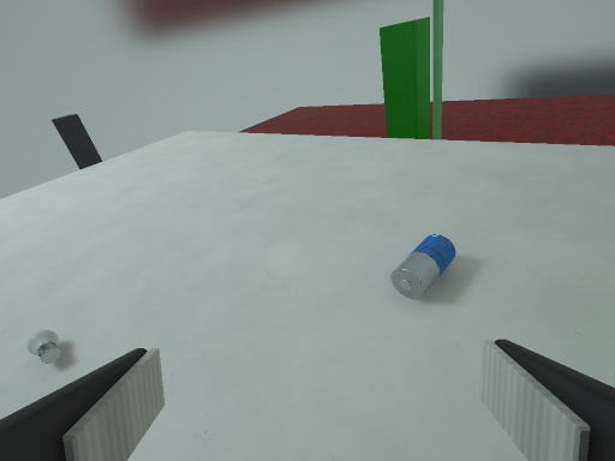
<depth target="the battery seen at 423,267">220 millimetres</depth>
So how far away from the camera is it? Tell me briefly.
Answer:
No need to estimate: it's 220 millimetres.
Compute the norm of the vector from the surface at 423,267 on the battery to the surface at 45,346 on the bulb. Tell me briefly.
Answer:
278 millimetres
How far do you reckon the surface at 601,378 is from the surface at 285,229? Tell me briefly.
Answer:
It comes to 263 millimetres.
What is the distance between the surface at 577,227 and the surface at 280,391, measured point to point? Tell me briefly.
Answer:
Straight line: 261 millimetres.
